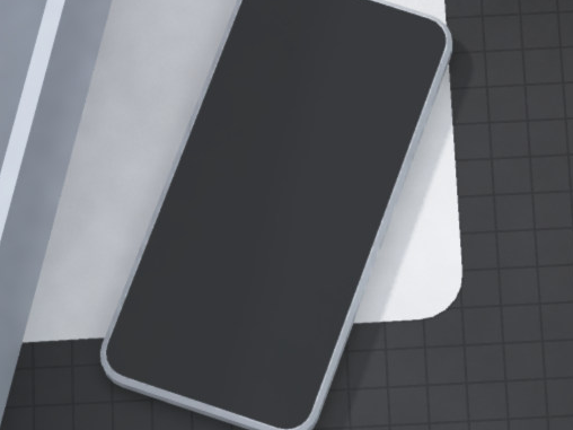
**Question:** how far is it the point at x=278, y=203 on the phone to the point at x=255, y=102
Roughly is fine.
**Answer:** ~4 centimeters

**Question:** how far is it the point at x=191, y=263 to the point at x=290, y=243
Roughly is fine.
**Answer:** ~3 centimeters

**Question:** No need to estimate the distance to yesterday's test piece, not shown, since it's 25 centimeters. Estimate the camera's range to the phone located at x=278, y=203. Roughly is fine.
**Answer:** ~107 centimeters

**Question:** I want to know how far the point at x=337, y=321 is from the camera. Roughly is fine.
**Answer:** ~105 centimeters

